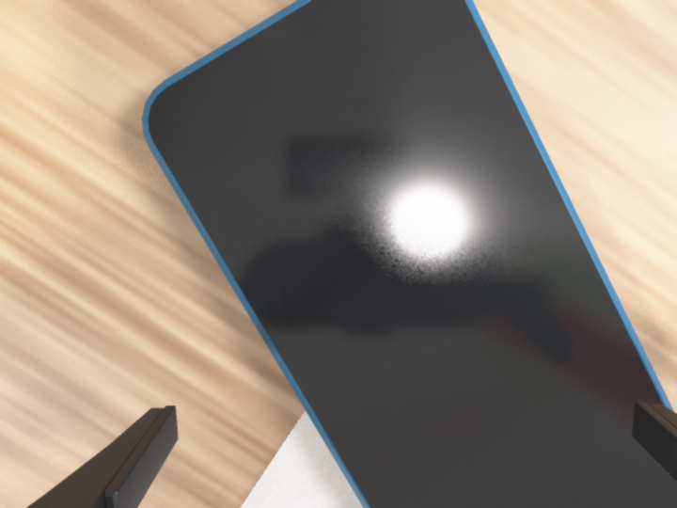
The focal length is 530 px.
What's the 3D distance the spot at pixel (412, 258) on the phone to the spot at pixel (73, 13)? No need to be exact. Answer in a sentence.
The distance from the spot at pixel (412, 258) on the phone to the spot at pixel (73, 13) is 9 cm.
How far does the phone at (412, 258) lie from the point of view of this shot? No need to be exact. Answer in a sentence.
The phone at (412, 258) has a depth from the camera of 12 cm.
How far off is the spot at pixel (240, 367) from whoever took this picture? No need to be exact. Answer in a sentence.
The depth of the spot at pixel (240, 367) is 13 cm.
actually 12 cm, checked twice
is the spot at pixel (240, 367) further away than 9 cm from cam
Yes
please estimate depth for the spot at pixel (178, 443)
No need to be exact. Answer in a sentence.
The distance from the camera to the spot at pixel (178, 443) is 12 cm.
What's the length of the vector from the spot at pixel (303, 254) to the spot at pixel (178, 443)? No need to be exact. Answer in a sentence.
The vector from the spot at pixel (303, 254) to the spot at pixel (178, 443) has a length of 6 cm.
